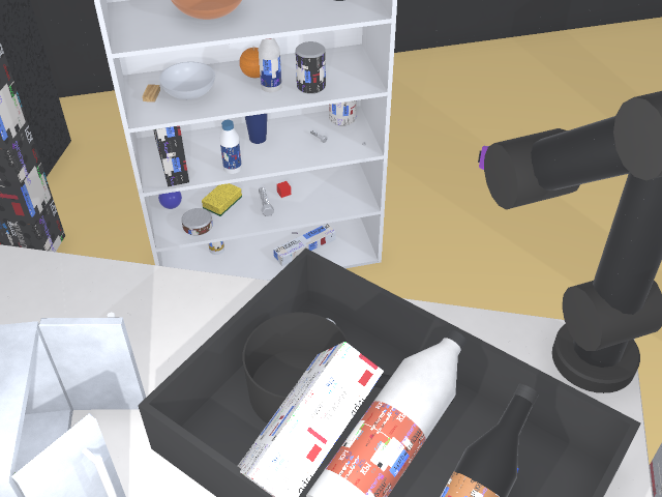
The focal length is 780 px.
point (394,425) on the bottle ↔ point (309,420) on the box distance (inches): 5
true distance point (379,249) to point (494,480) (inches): 55
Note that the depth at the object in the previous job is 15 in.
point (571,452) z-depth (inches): 48
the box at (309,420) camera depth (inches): 39
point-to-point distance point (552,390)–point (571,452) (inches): 5
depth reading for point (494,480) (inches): 40
